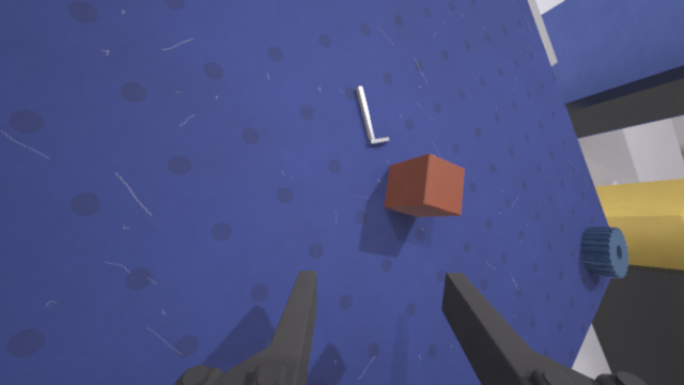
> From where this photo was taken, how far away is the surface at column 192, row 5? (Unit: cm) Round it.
The depth of the surface at column 192, row 5 is 11 cm.
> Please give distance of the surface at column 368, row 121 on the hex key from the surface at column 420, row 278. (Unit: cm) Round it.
In the real scene, the surface at column 368, row 121 on the hex key and the surface at column 420, row 278 are separated by 9 cm, point to point.
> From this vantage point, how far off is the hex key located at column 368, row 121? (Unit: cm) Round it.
The hex key located at column 368, row 121 has a depth from the camera of 14 cm.
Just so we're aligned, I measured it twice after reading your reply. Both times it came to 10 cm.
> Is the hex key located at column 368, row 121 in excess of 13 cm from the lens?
no
